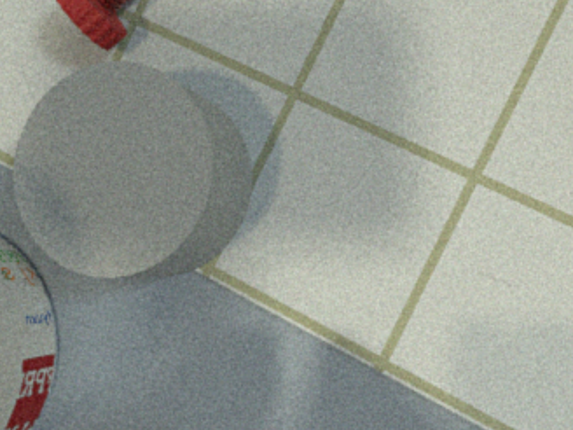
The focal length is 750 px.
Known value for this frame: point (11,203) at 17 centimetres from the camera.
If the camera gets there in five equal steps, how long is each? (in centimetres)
3.4 centimetres.
